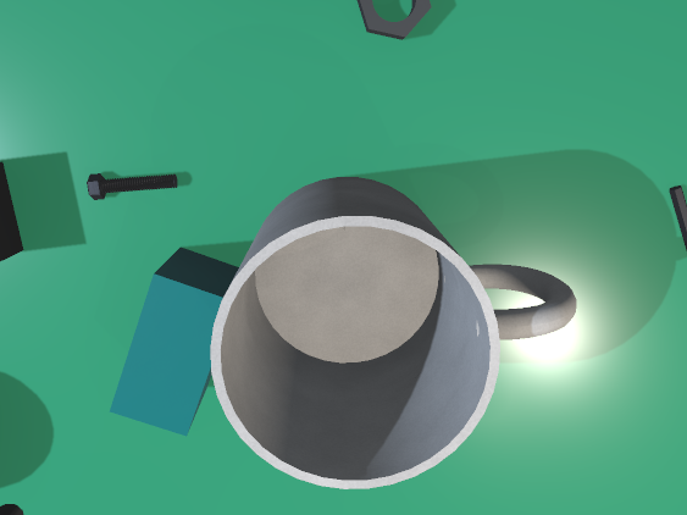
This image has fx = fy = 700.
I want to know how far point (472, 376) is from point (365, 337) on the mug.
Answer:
My estimate is 9.2 cm.
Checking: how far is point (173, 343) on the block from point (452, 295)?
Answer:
Around 10.8 cm, point to point.
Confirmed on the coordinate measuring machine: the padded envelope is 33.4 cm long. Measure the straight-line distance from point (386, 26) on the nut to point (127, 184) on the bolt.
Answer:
12.3 cm or so.
